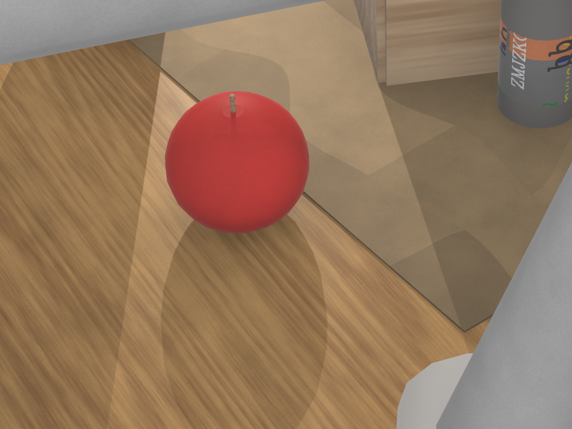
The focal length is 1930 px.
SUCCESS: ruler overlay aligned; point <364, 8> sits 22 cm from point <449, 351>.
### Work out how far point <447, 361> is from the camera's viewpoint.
It's 67.5 cm away.

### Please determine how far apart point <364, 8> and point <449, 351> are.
I'll go with the given 22 cm.

